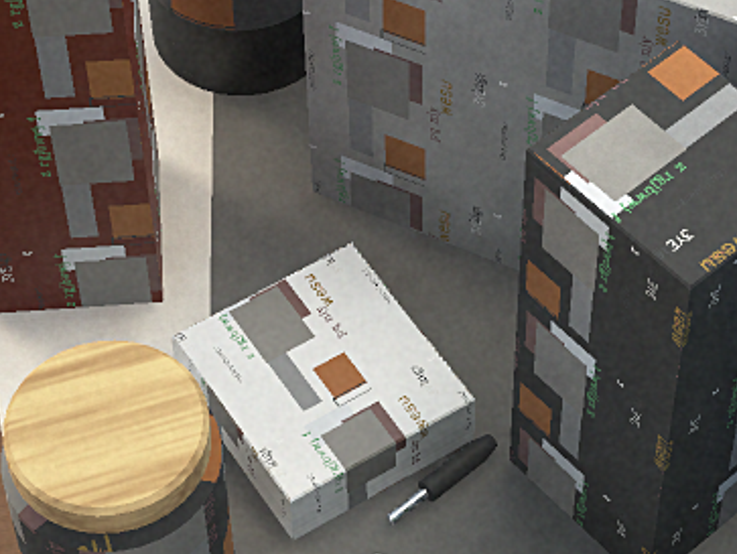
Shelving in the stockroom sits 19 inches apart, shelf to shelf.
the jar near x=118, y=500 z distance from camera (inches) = 32
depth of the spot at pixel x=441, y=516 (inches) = 37
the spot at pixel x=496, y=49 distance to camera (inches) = 35
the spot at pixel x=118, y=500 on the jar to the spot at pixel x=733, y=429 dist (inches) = 8
